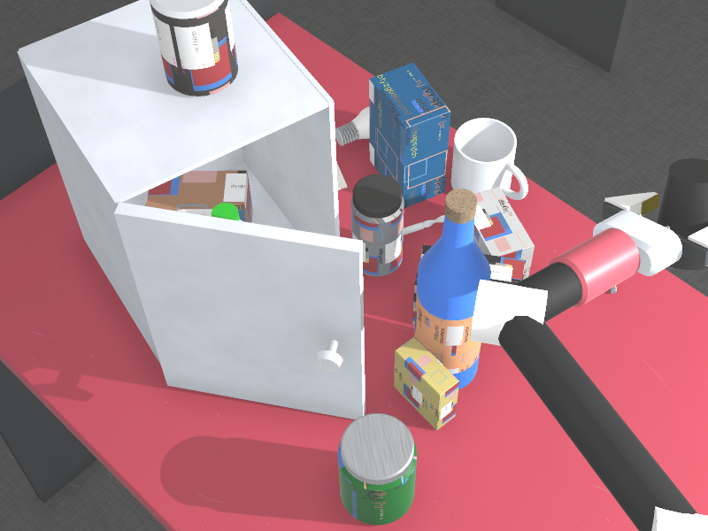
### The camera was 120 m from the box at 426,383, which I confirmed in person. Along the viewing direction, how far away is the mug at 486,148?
It's about 144.3 centimeters away.

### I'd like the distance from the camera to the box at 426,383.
About 117.5 centimeters, going by the photo. Is 120 m a typo?

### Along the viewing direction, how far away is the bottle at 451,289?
It's 110 centimeters away.

